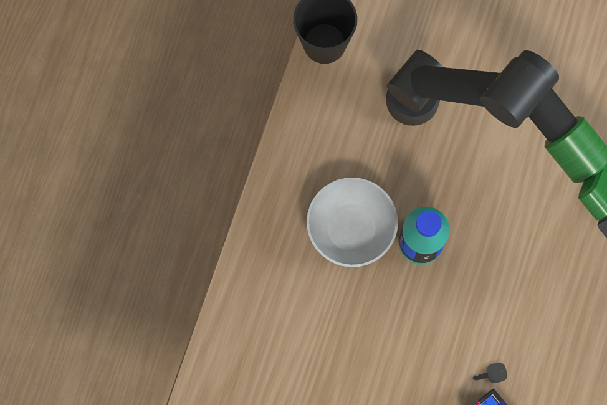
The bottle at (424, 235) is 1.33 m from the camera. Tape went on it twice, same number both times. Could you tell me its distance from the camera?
1.33 m
